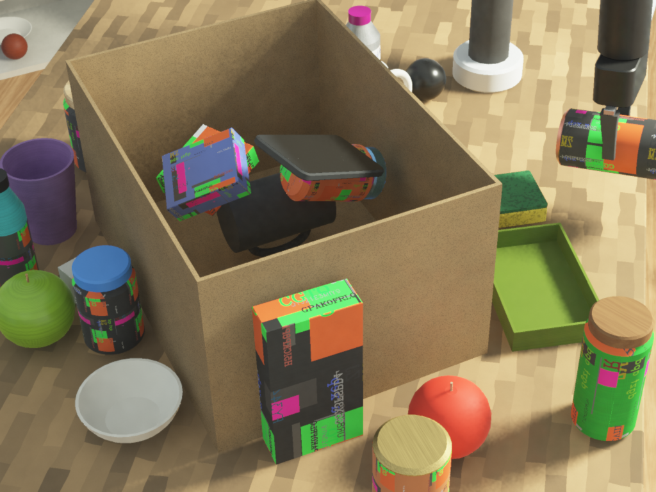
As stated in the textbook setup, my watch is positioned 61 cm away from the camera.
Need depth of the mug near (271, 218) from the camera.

approx. 128.8 cm

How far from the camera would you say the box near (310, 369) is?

approx. 108 cm

